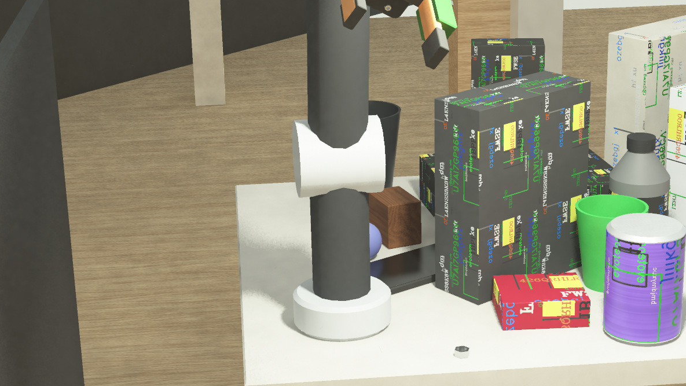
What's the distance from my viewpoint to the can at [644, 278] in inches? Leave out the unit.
52.3
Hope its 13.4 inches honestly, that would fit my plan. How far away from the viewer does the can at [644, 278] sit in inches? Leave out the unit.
52.3
